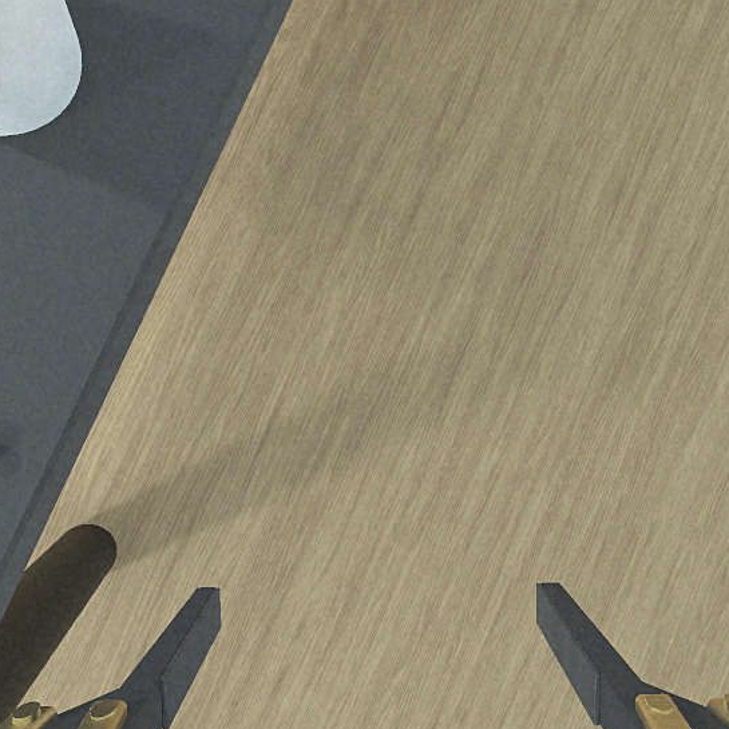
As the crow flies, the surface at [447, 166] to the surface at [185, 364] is 0.561m.
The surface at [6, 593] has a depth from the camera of 0.191m.
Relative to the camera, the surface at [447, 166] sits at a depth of 0.907m.
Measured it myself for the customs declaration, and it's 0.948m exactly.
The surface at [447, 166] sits 0.948m from the camera.
